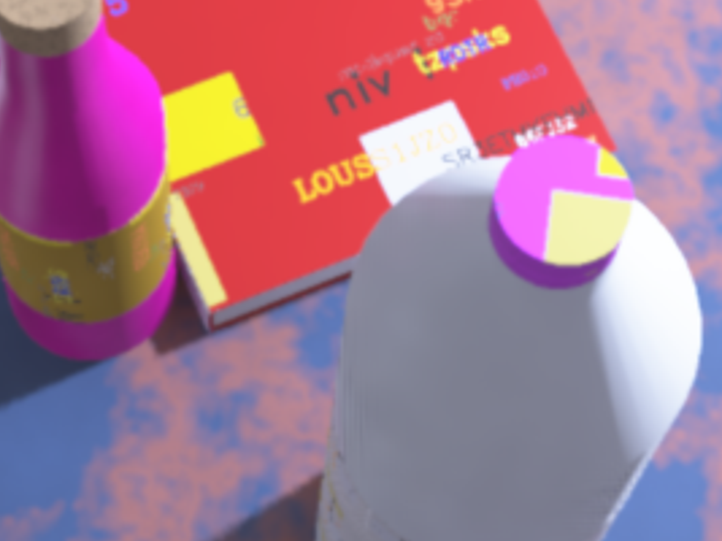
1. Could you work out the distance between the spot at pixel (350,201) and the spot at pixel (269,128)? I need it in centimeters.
4 centimetres or so.
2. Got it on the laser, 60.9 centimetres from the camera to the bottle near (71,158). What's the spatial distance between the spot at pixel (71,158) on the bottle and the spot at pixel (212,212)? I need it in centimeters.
It comes to 13.7 centimetres.
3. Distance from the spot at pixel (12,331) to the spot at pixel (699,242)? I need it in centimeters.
Straight line: 22.9 centimetres.
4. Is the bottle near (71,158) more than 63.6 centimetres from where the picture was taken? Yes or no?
no
